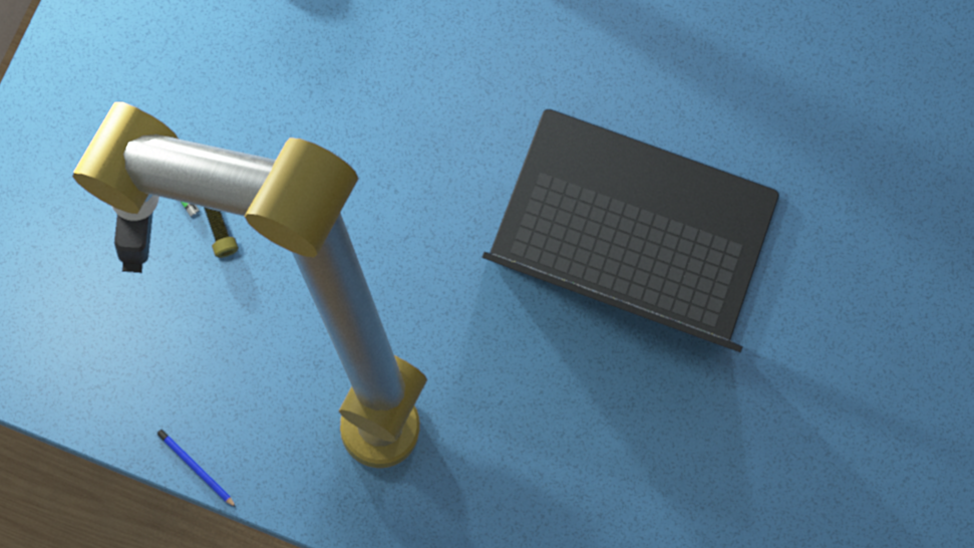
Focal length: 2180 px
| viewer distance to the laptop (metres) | 2.7 |
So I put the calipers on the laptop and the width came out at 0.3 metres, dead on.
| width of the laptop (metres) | 0.3 |
